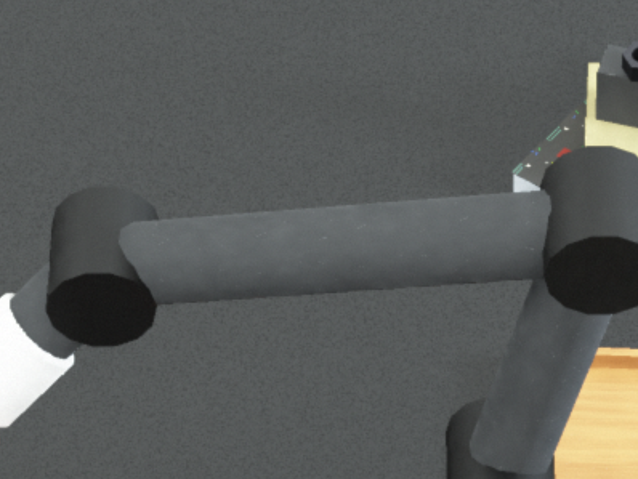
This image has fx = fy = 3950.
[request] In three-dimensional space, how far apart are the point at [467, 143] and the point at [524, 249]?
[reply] 0.69 metres
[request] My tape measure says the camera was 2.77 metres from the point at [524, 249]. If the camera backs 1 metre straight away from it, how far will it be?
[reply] 3.77 metres
